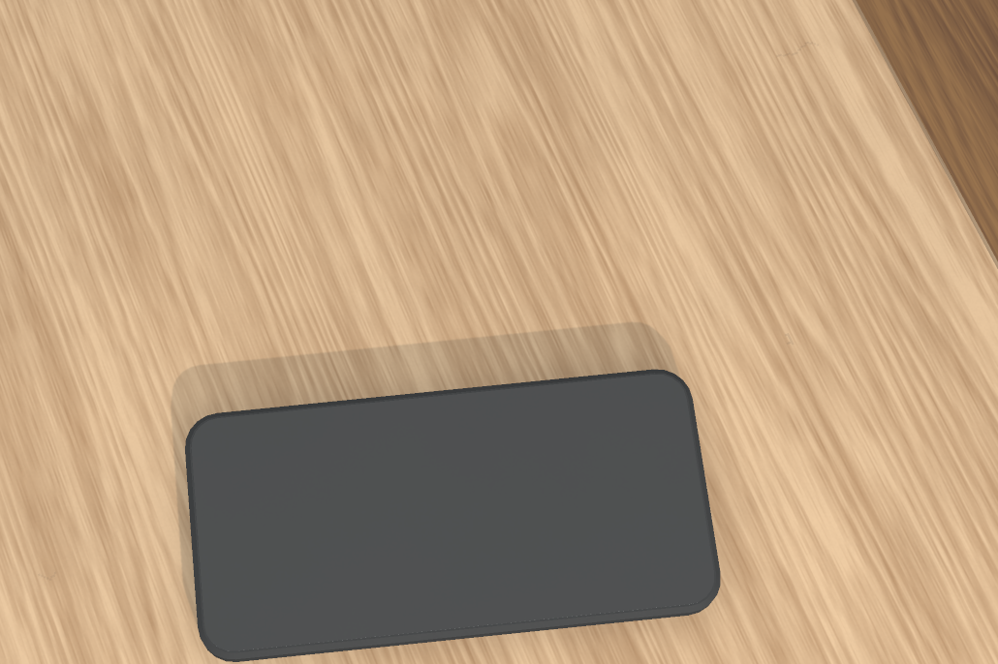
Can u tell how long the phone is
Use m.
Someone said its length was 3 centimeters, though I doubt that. 0.143 m
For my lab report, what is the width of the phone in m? 0.069 m
